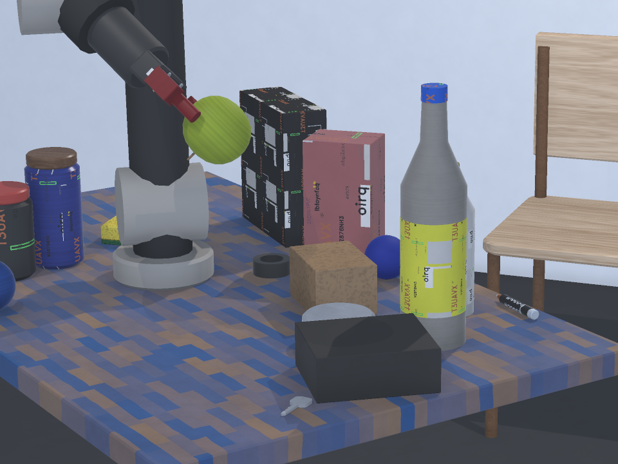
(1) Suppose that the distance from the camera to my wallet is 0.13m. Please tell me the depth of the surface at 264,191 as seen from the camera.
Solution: 2.55m
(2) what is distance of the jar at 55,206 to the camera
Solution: 2.4m
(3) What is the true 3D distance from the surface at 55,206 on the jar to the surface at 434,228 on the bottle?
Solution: 0.58m
